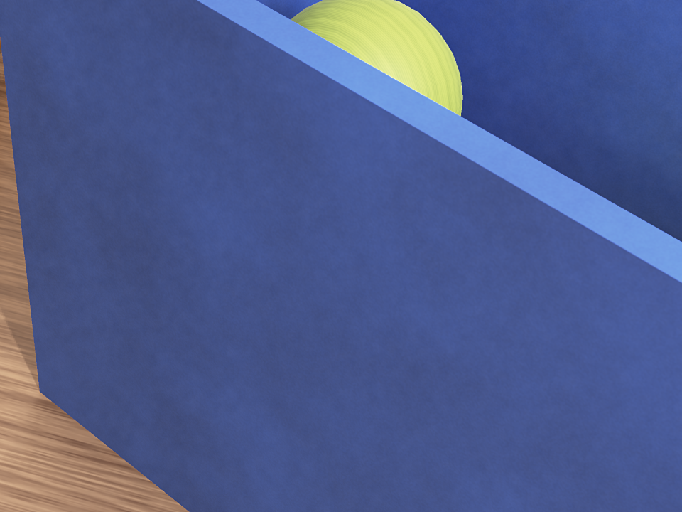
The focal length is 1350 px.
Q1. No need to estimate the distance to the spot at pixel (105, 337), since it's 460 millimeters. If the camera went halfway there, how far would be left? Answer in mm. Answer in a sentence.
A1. It works out to 230 millimeters.

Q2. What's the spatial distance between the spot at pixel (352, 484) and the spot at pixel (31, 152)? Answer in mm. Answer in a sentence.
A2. I get 146 millimeters.

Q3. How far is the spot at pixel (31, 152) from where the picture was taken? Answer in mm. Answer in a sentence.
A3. The camera is 428 millimeters from the spot at pixel (31, 152).

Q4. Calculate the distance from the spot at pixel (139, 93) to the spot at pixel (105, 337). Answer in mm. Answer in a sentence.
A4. It comes to 117 millimeters.

